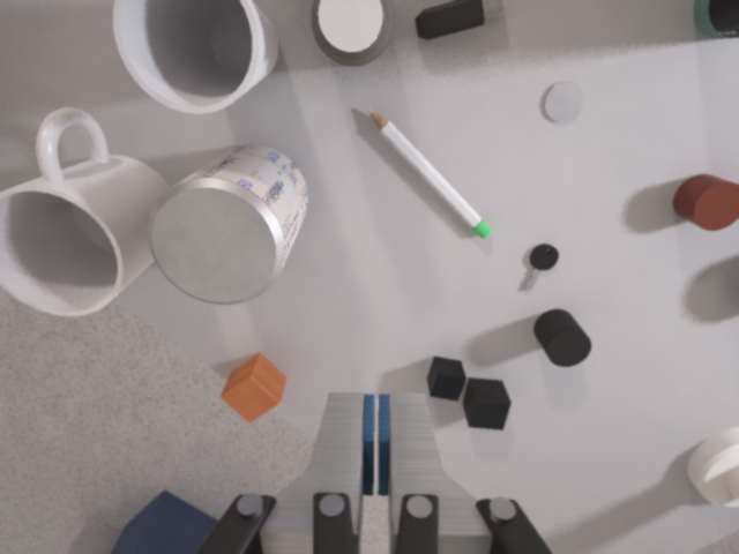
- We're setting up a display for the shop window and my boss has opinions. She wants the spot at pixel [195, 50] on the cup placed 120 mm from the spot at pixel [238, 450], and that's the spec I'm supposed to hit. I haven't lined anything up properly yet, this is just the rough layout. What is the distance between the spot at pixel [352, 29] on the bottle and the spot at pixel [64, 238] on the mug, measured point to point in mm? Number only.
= 260
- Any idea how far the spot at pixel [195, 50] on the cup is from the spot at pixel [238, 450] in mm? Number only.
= 1325
